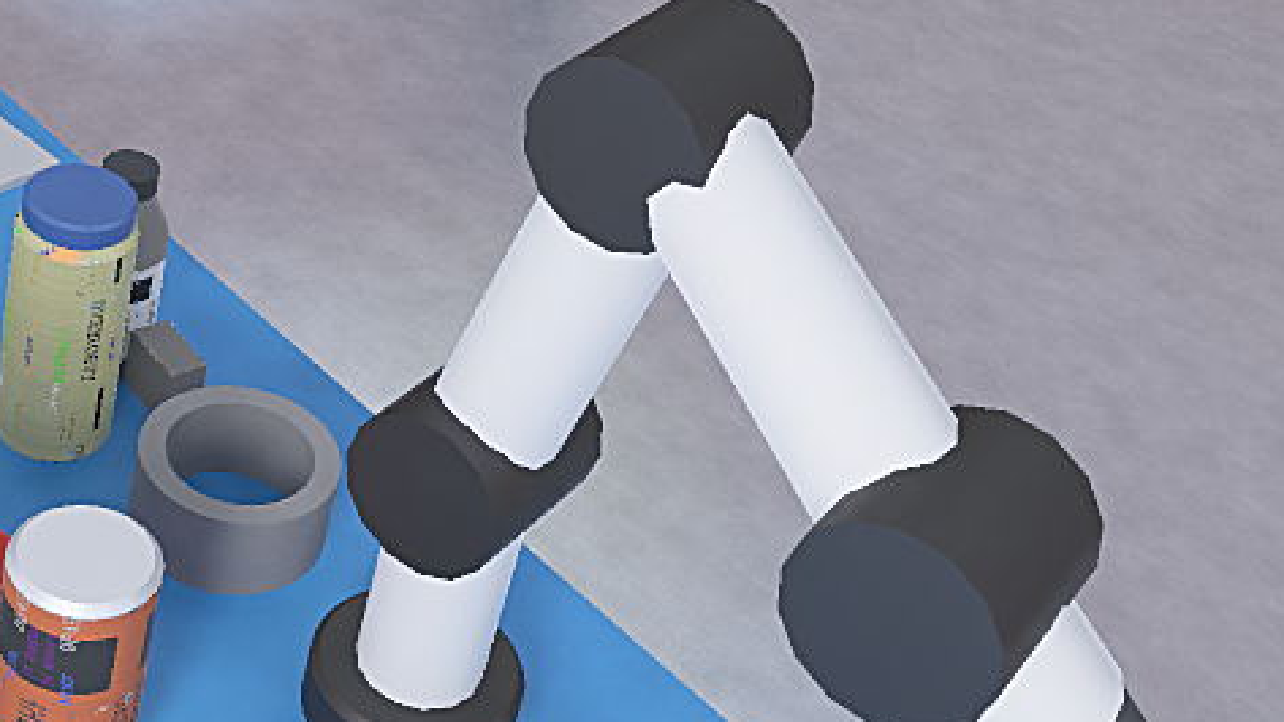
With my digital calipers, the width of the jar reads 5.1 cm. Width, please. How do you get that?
True span ~ 5.1 cm (from the question)
No estimate is needed, so the answer is 5.1 cm.
